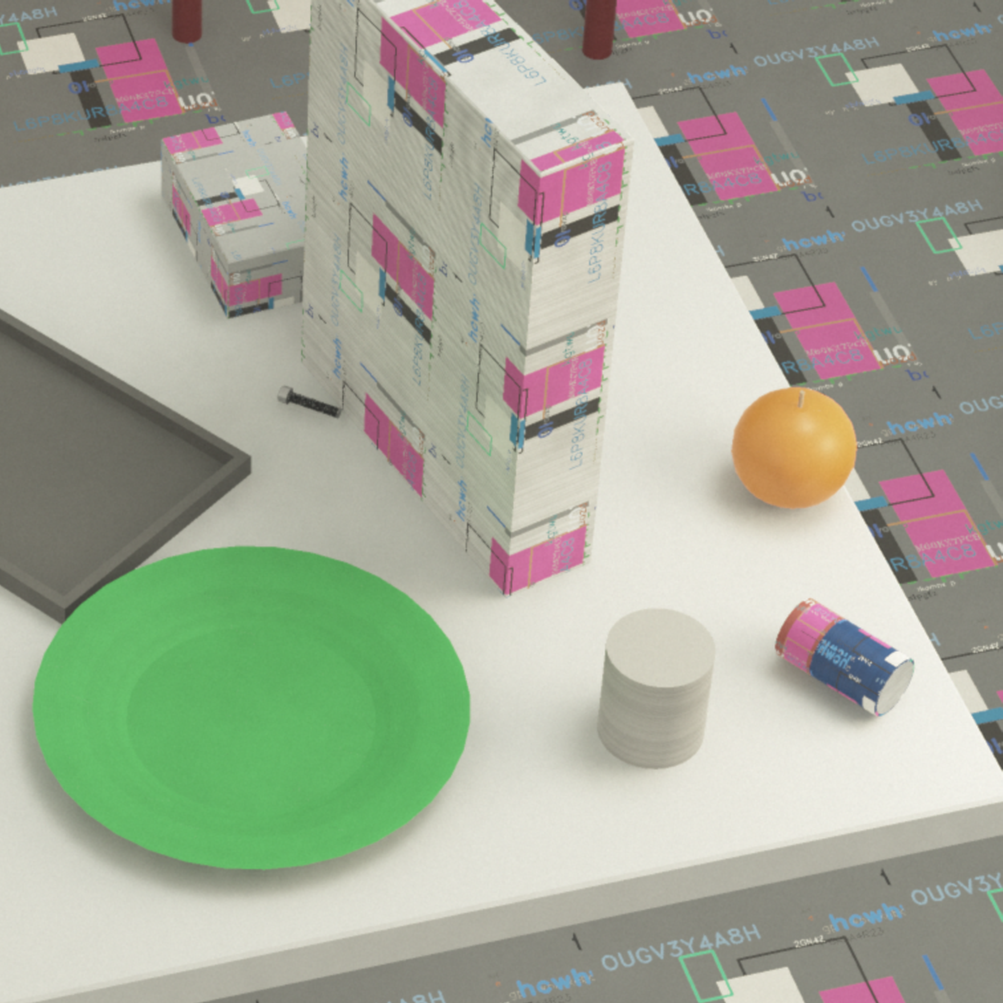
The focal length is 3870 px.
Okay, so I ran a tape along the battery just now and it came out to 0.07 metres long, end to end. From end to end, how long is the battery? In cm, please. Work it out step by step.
Physical size = 7.0 cm (as stated)
There's nothing to calculate: the length is 7.0 cm.
